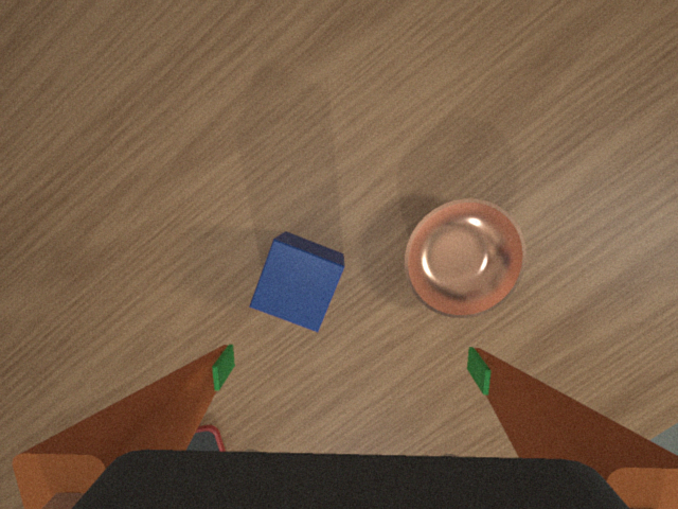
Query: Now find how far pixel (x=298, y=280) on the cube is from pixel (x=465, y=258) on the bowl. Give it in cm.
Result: 15.5 cm.
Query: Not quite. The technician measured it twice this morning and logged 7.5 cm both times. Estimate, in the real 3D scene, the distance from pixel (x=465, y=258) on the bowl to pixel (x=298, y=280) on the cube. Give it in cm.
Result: 7.5 cm.
